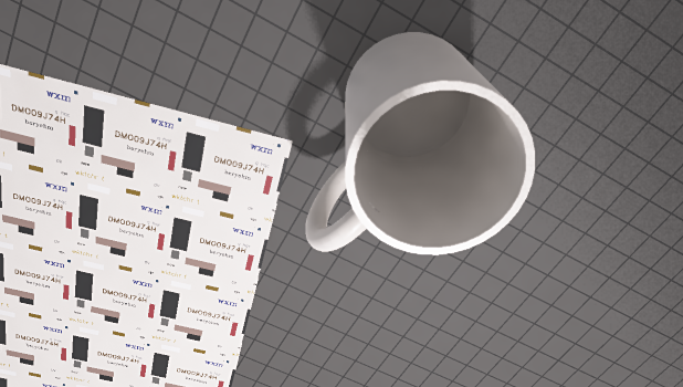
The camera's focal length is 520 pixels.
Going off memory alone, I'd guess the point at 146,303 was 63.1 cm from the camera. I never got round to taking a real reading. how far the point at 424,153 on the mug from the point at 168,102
Roughly 13.7 cm in a straight line.
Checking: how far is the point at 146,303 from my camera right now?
The depth is 33 cm.
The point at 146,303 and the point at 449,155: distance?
Looks like 21 cm.
